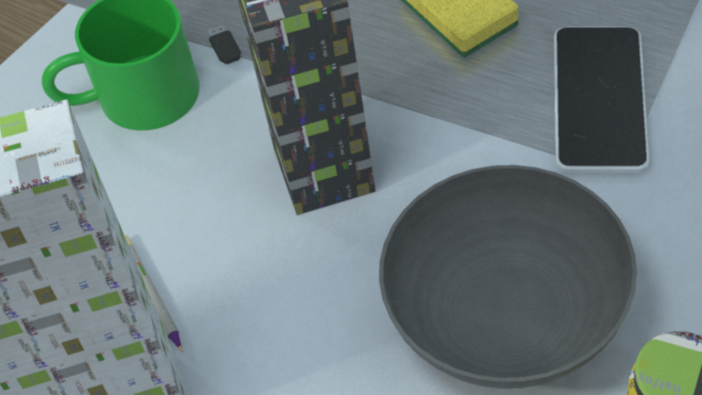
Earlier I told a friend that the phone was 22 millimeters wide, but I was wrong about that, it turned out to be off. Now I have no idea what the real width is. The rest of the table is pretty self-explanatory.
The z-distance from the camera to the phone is 1090 millimeters.
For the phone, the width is 73 millimeters.
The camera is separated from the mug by 1115 millimeters.
